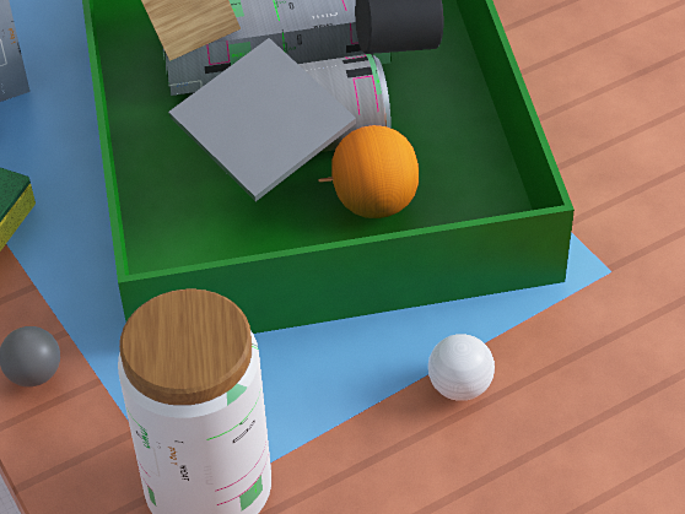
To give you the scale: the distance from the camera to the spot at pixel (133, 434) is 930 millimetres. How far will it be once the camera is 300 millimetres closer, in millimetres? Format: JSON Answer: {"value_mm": 630}
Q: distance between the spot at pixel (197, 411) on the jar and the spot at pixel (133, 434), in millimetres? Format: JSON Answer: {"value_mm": 68}
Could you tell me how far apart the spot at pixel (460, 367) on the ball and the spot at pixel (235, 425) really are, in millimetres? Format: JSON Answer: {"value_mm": 177}
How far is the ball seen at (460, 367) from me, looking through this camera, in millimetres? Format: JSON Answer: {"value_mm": 1013}
